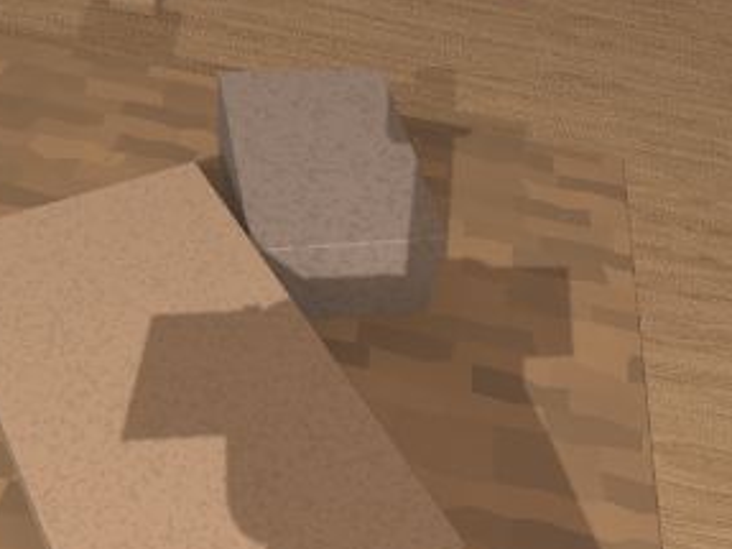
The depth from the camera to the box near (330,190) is 36 cm.
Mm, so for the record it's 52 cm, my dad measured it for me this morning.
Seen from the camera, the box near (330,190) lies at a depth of 52 cm.
